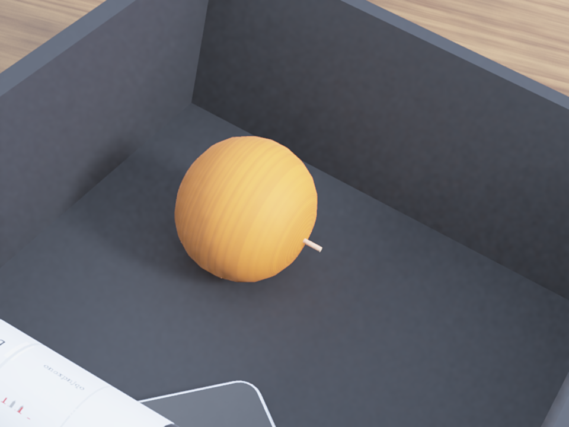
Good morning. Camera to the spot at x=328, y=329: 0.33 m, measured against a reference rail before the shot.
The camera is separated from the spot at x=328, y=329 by 0.33 m.
